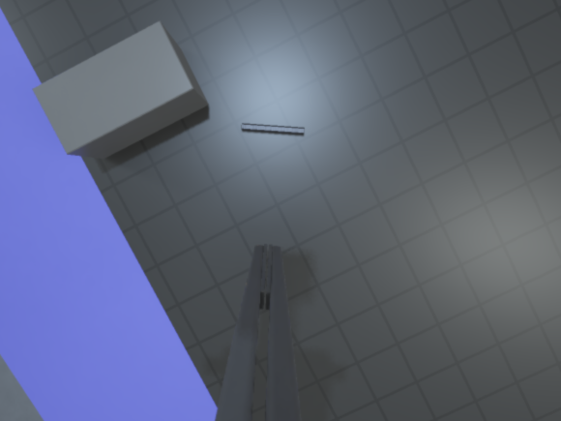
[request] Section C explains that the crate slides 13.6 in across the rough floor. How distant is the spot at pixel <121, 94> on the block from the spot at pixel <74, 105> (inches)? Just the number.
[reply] 1.2
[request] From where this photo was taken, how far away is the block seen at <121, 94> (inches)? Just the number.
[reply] 7.8
